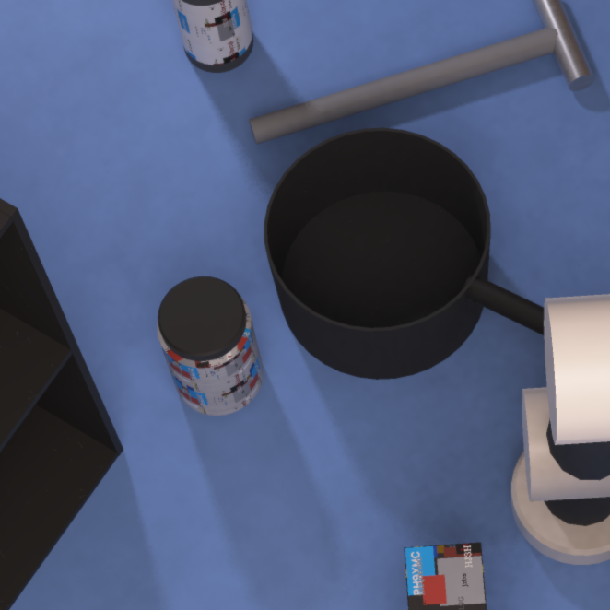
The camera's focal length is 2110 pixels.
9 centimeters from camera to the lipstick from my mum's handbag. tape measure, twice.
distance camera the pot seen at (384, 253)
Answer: Around 197 centimeters.
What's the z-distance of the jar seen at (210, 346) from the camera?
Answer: Around 180 centimeters.
